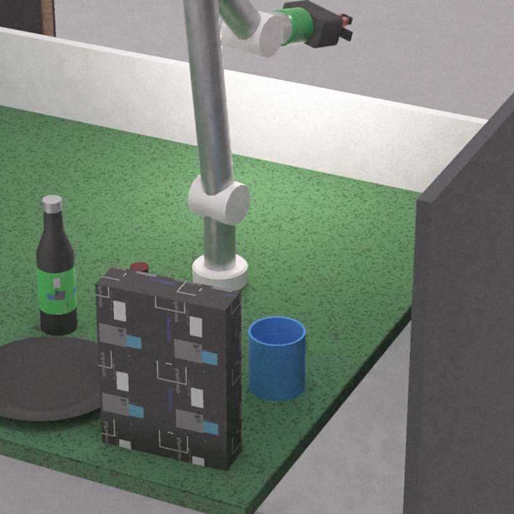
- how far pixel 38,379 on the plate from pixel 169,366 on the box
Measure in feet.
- about 1.1 feet
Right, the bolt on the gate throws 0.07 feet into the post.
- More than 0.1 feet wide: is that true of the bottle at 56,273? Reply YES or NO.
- YES
